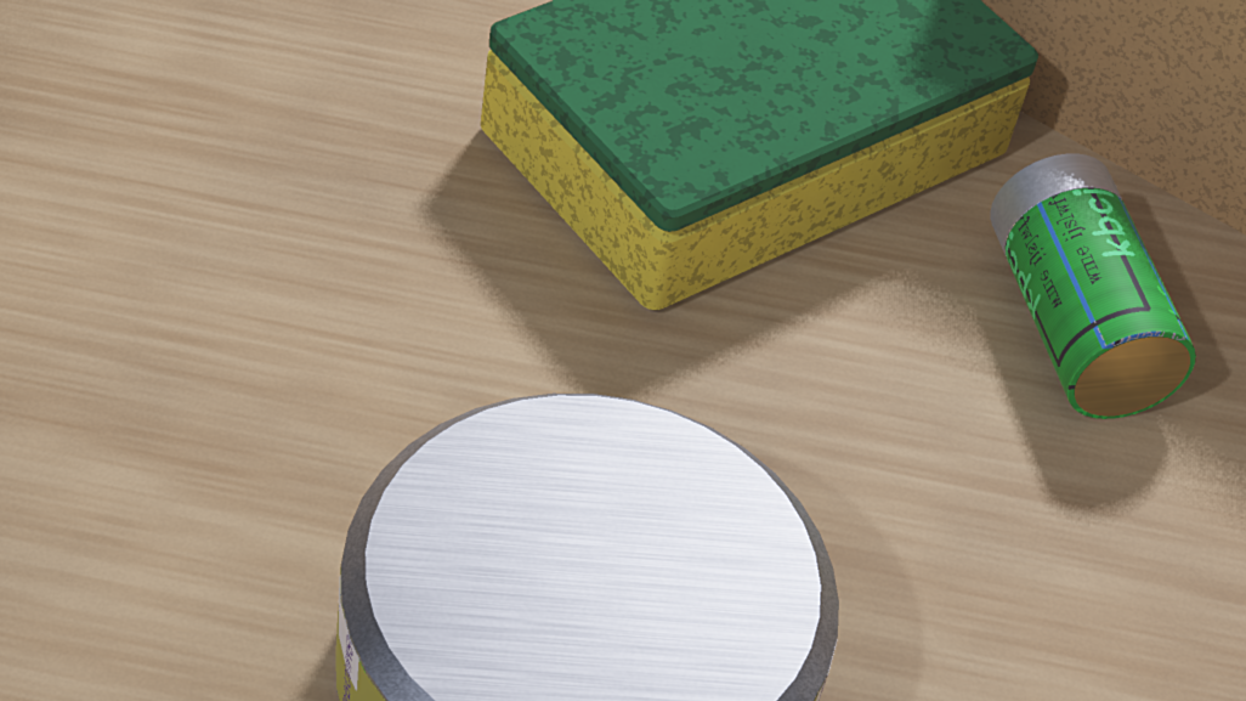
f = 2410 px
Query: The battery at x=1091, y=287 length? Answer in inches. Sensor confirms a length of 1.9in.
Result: 1.9
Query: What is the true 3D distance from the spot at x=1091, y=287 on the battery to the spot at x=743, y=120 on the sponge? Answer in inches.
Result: 2.6
